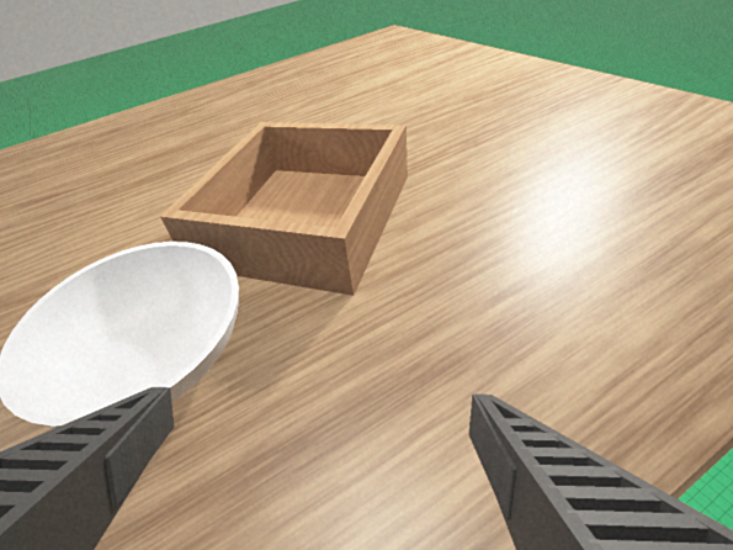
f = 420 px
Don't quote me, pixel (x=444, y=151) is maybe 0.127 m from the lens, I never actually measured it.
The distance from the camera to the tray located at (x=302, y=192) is 0.295 m.
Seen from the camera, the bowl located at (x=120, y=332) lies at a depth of 0.21 m.
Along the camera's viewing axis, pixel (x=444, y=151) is 0.324 m out.
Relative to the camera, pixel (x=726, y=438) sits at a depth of 0.153 m.
